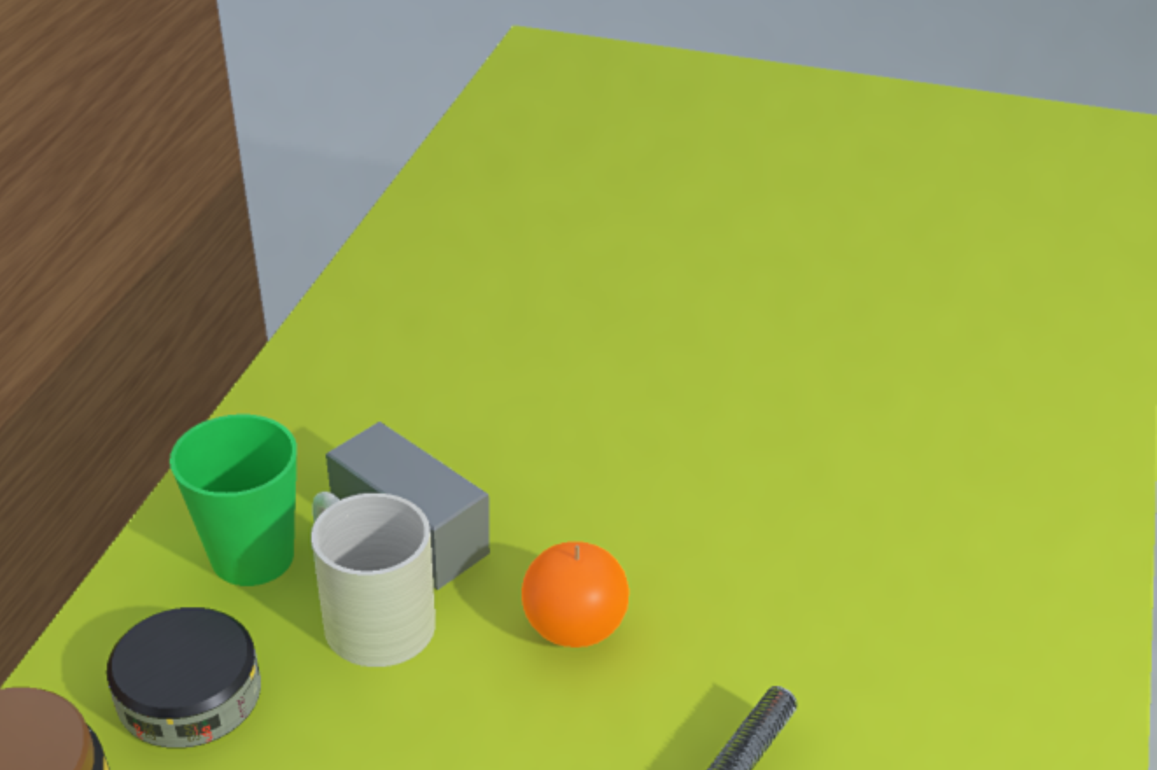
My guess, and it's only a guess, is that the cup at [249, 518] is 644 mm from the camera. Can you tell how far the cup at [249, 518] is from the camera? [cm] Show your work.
True size: about 10.5 cm
Edges: (233, 415), (233, 583)
Size in the image = 583 - 415 = 168 px
Focal length: about 1410 px
Distance = focal length * true size / size in the image = 1410 * 10.5 / 168 = 88.1 cm
